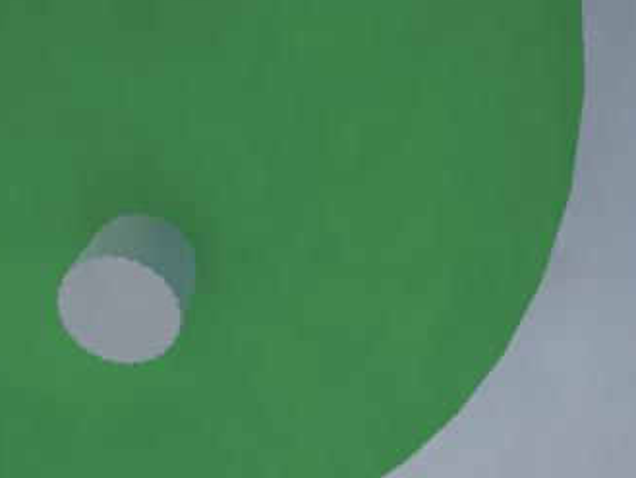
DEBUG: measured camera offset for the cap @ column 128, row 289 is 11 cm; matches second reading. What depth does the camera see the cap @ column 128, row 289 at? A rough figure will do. 11 cm
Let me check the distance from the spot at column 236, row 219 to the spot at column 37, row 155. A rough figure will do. 4 cm
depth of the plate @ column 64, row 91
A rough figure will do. 12 cm
